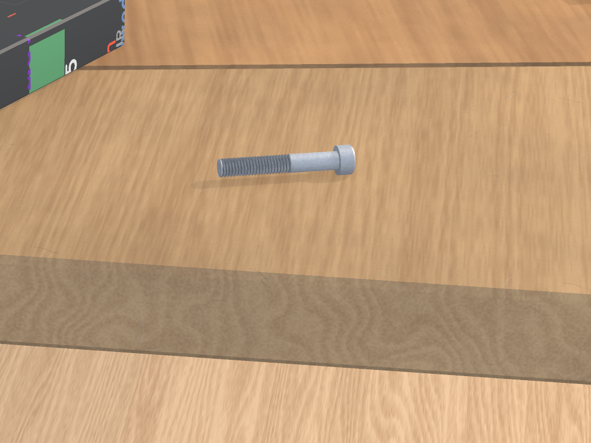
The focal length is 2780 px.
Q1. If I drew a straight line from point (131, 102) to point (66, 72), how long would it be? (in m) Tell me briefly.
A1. Just about 0.03 metres.

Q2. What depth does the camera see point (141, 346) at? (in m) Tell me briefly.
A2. It's 0.81 metres away.

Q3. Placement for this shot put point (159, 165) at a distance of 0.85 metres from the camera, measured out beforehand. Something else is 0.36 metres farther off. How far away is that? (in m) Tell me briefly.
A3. It works out to 1.21 metres.

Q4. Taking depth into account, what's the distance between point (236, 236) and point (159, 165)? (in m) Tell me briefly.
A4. 0.06 metres

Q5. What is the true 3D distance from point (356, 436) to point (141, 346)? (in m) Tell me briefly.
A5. 1.71 metres

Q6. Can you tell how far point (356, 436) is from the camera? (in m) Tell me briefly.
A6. The camera is 2.49 metres from point (356, 436).

